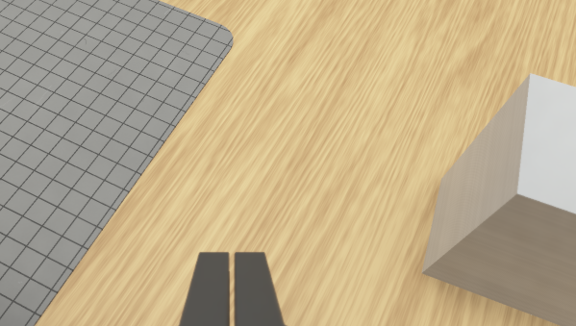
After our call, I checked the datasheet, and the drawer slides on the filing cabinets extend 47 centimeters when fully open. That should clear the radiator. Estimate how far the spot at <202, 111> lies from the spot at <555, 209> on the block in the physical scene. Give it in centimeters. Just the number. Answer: 13.5
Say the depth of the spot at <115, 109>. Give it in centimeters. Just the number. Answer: 19.2
